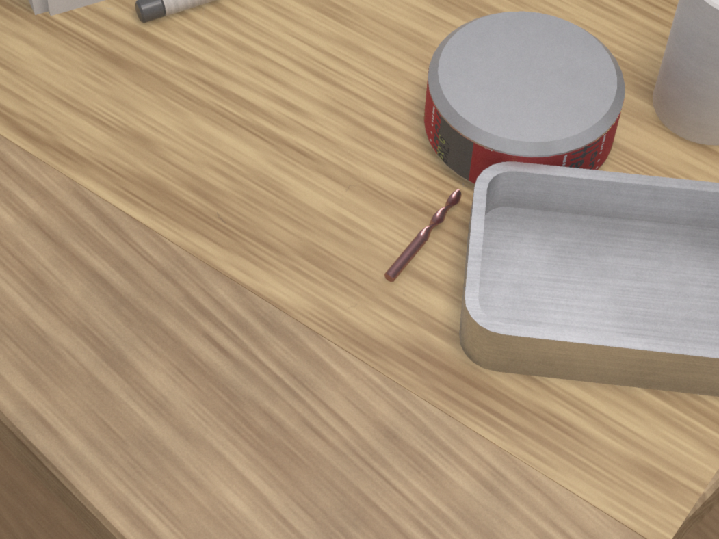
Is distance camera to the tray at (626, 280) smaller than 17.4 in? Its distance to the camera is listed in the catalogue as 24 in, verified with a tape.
no
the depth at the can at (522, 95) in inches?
24.6
